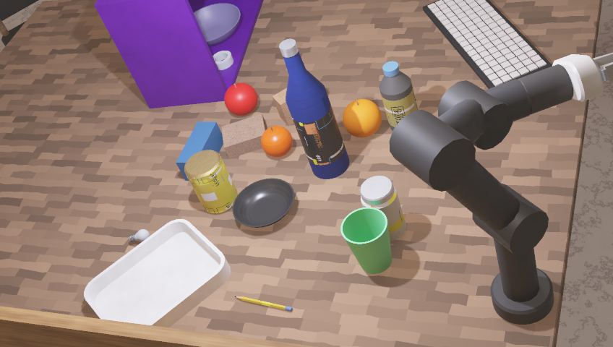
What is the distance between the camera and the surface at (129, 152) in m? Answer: 1.85 meters
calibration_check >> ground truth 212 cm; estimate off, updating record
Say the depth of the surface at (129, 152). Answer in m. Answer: 2.12 meters
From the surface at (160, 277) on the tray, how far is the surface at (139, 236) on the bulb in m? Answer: 0.13 meters
